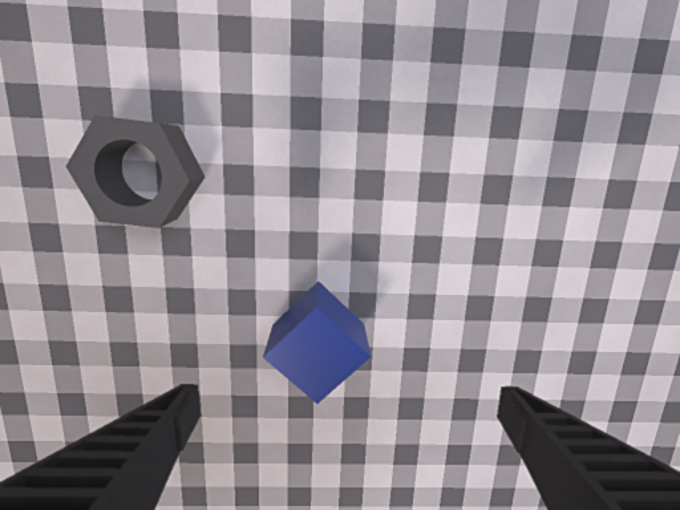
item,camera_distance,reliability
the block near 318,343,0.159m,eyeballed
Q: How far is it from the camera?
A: 0.155m
